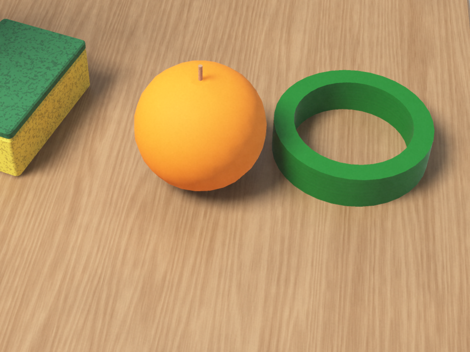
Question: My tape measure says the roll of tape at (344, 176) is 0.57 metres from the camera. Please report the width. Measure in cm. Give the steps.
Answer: Distance from the camera = 57.0 cm (from the question)
Endpoints: (272, 132), (431, 144)
Size in pixels = √((431 - 272)² + (144 - 132)²) = 159 px
Focal length ≈ 920 px
Real size = distance from the camera · size in pixels / focal length = 57.0 · 159 / 920 = 9.9 cm
